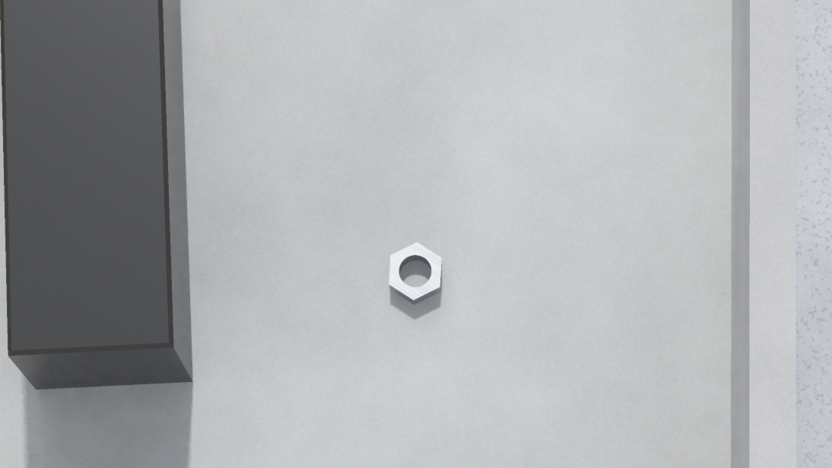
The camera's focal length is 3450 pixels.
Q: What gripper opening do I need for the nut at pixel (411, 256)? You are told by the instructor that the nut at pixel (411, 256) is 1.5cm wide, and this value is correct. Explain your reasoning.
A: Actual size = 1.5 cm (as stated)
Answer: 1.5 cm
